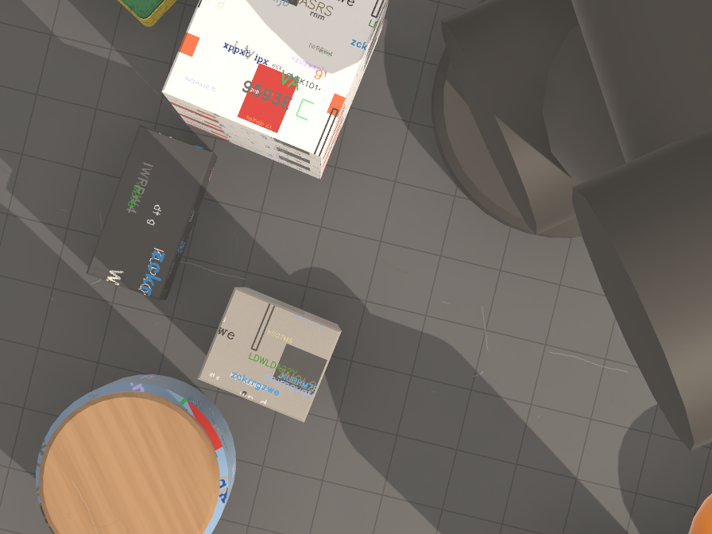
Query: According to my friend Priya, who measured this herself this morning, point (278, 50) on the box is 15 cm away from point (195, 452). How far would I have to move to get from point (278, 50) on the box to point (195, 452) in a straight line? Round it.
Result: I get 15 cm.
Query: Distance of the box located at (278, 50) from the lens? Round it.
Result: 84 cm.
